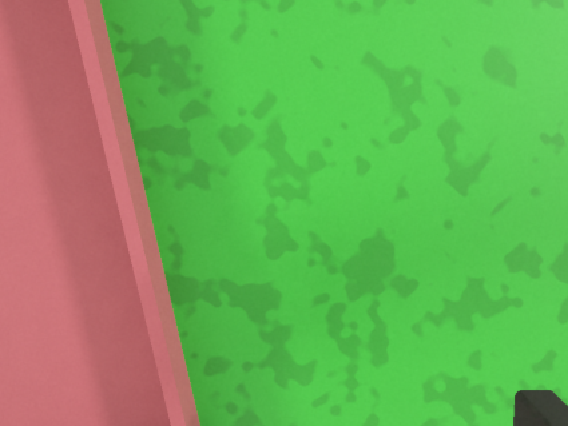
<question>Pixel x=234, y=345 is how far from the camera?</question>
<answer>Approximately 0.147 m</answer>
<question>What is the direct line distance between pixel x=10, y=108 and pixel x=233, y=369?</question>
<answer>Approximately 0.074 m</answer>
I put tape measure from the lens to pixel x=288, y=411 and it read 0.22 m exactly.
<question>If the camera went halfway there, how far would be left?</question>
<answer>0.11 m</answer>
